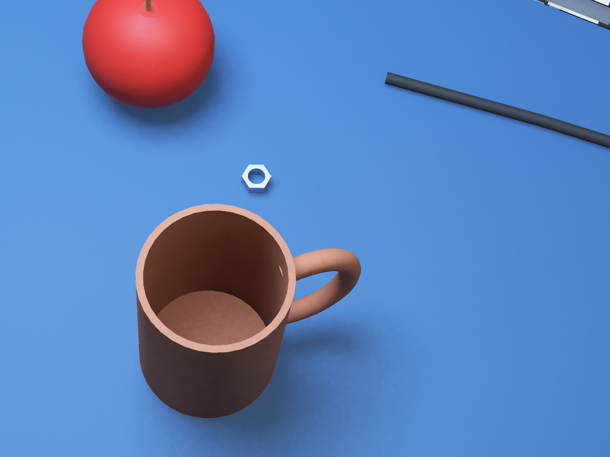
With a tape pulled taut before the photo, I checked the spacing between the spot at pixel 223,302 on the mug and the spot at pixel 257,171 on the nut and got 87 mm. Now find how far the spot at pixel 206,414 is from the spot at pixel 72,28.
264 mm

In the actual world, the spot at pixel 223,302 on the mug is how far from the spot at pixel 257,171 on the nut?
87 mm

